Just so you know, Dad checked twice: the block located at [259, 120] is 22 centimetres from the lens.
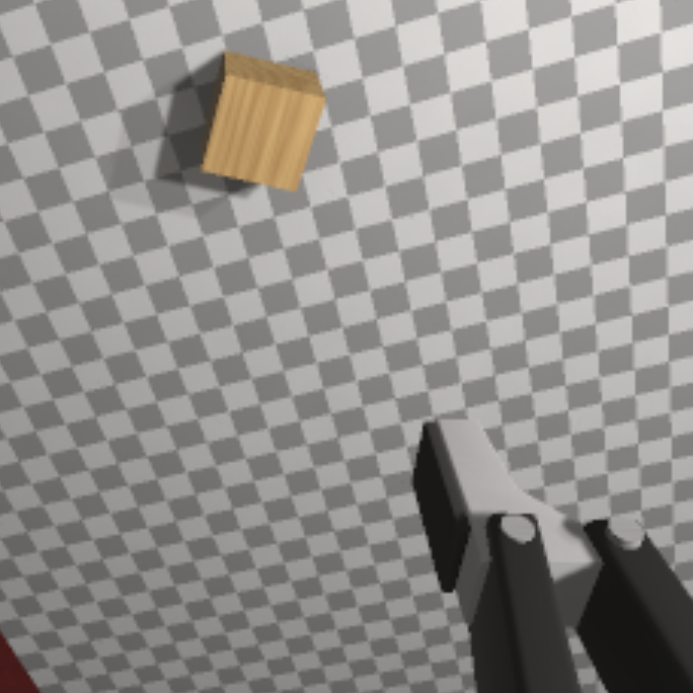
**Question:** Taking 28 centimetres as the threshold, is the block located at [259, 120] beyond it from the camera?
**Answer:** No

